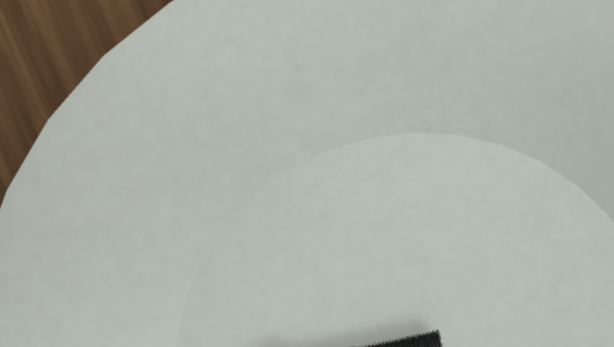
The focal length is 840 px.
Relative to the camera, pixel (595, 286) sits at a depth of 20 centimetres.
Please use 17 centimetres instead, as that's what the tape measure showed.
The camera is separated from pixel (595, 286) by 17 centimetres.
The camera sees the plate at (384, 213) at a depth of 17 centimetres.
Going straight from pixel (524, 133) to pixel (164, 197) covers 7 centimetres.
